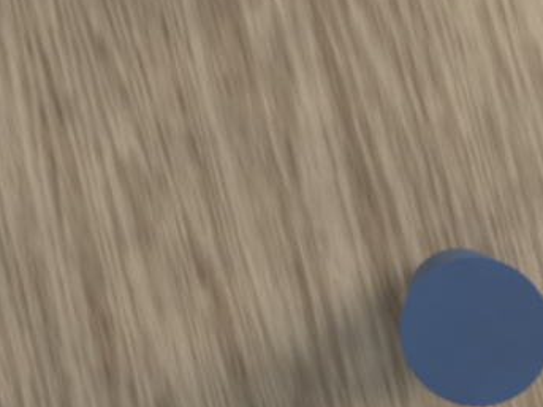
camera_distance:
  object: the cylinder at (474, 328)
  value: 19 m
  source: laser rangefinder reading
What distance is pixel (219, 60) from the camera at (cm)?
29.7 cm
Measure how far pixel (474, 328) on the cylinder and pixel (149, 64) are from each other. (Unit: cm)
18 cm
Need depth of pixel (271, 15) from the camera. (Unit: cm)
29.3 cm
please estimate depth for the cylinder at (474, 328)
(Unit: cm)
Roughly 18.8 cm. The 19 m figure must have the wrong number or unit.
